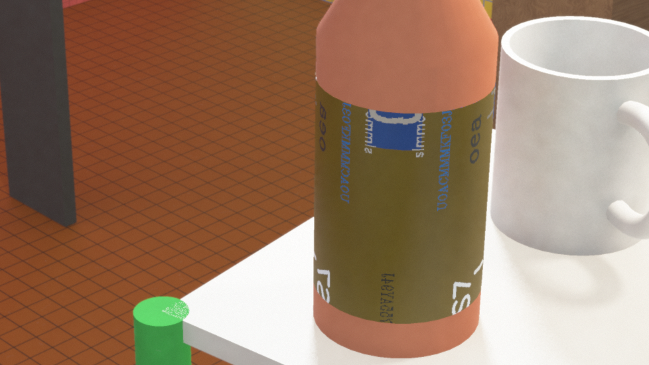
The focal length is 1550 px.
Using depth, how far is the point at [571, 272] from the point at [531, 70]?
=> 84 mm
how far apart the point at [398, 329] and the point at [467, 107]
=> 88 mm
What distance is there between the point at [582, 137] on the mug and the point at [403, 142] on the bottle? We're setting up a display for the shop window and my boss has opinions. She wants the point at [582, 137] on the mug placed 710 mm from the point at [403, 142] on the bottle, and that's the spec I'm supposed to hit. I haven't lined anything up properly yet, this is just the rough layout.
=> 114 mm
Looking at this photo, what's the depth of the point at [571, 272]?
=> 623 mm
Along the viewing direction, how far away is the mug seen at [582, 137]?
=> 611 mm
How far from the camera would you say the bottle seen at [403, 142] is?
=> 526 mm
